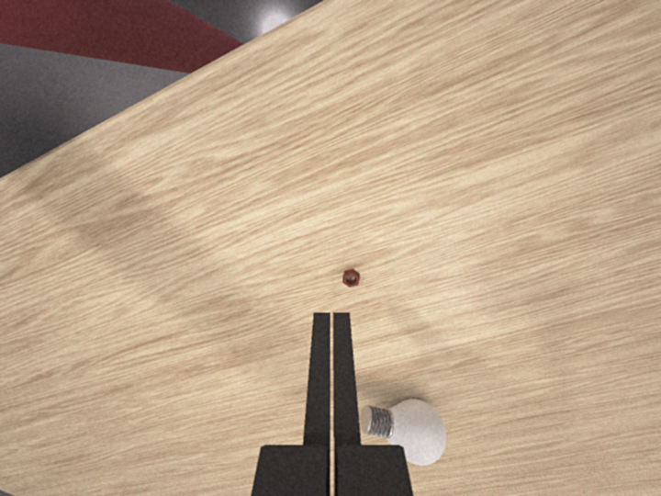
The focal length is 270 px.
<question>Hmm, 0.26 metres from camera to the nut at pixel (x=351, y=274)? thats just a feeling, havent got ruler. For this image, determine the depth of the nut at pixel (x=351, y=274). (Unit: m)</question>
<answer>about 0.21 metres</answer>
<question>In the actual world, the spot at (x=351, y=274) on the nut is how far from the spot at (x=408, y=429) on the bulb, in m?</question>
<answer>about 0.174 metres</answer>
